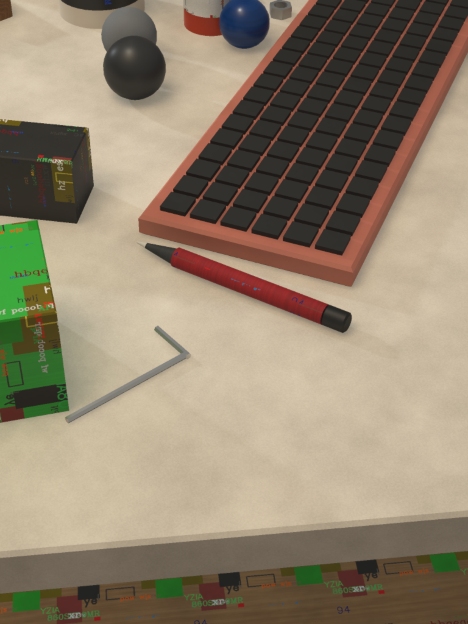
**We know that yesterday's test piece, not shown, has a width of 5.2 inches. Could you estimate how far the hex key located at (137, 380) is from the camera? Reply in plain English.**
21.8 inches, roughly.

